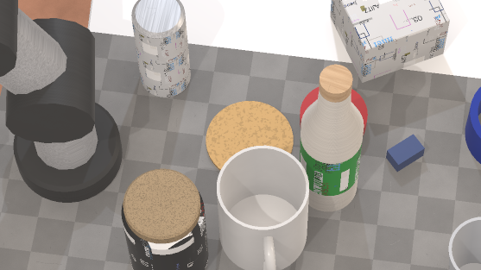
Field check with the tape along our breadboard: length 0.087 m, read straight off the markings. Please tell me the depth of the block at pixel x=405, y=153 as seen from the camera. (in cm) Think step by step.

Physical span ~ 3.7 cm
Edges: (390, 162), (420, 143)
Span in pixels = sqrt((420 - 390)**2 + (162 - 143)**2) = 36 px
Focal length ~ 1650 px
Distance = focal length * physical span / span in pixels = 1650 * 3.7 / 36 = 169.6 cm
